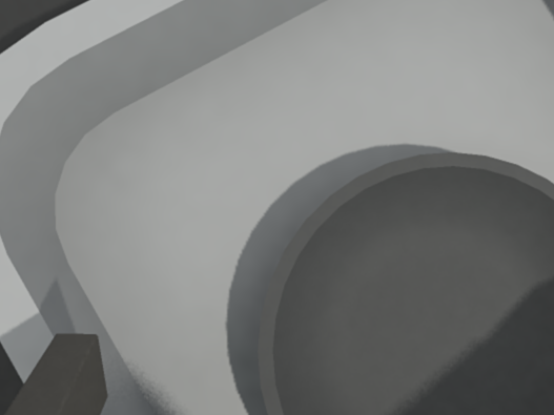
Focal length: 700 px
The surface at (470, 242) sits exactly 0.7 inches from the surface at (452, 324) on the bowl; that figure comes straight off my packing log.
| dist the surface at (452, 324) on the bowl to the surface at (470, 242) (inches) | 0.7 |
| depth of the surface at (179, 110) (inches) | 6 |
